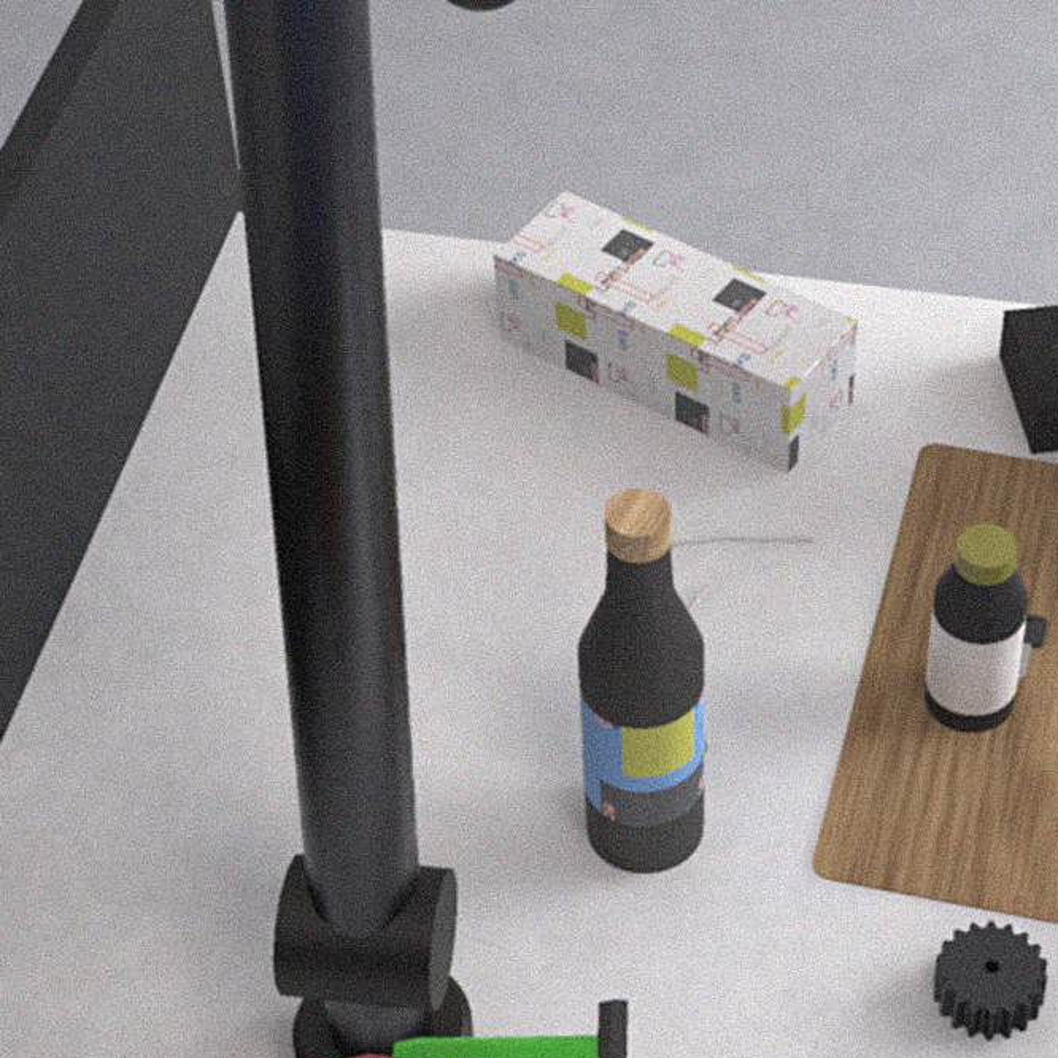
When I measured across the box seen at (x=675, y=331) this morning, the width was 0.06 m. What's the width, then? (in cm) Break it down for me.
Physical span: about 6.0 cm (as stated)
There's nothing to calculate: the width is 6.0 cm.
